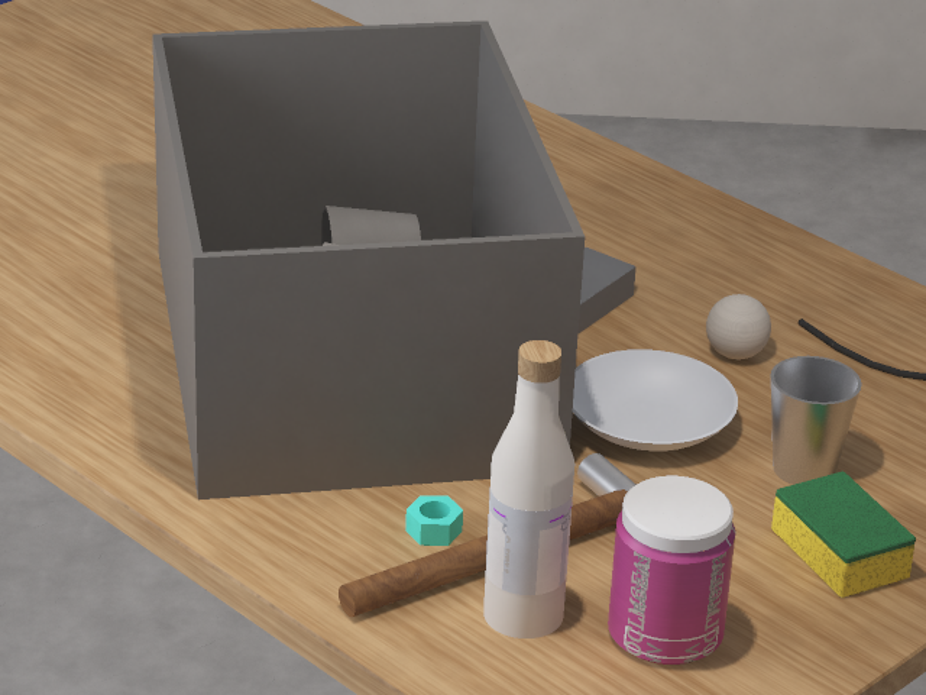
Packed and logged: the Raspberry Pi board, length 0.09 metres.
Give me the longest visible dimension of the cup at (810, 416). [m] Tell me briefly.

0.1 metres end to end.

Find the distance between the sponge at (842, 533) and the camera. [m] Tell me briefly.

Somewhere near 1.94 metres.

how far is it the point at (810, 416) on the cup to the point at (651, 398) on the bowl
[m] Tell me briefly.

Somewhere around 0.18 metres.

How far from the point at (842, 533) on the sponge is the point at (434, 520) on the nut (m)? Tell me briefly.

Roughly 0.31 metres.

